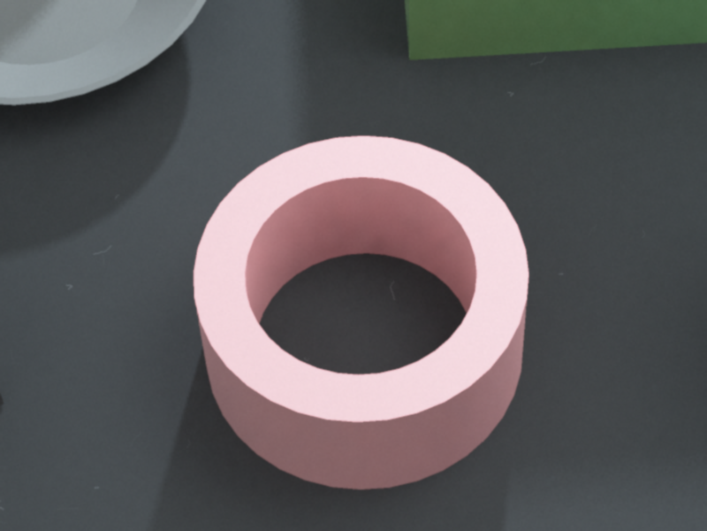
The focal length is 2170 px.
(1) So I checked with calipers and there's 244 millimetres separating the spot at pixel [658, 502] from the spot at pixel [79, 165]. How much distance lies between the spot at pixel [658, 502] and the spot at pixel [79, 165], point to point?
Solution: 244 millimetres.
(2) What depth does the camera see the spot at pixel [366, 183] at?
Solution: Approx. 731 millimetres.
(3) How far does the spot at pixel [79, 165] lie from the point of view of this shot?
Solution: Approx. 792 millimetres.
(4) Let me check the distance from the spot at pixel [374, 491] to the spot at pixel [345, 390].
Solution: Approx. 50 millimetres.
